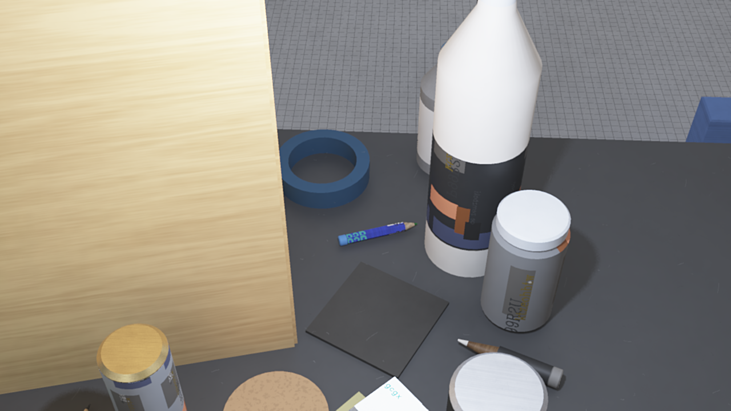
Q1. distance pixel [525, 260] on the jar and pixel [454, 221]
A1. About 98 mm, straight-line.

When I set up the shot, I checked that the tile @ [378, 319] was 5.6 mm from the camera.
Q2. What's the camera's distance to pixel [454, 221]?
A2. About 809 mm.

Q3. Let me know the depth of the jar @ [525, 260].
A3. I'd say 733 mm.

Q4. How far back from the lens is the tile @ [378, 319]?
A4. 5.6 mm can't be right. It looks like about 818 mm.

